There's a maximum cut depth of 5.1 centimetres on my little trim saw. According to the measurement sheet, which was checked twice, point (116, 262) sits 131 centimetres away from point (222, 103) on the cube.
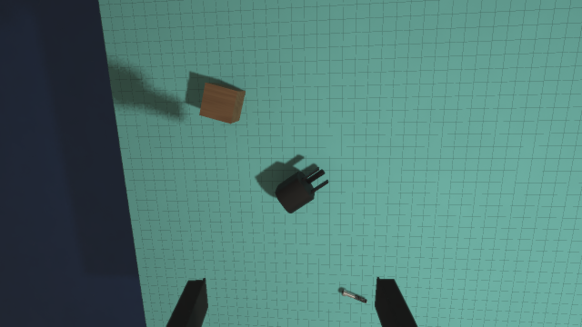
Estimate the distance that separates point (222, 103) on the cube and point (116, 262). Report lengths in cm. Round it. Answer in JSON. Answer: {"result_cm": 131}
